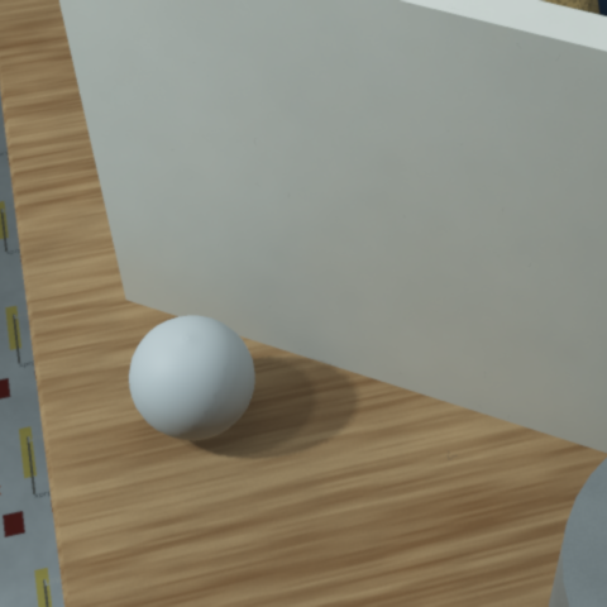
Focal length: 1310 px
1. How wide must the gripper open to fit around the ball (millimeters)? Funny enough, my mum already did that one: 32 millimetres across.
32 millimetres.
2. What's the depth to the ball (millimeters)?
330 millimetres.
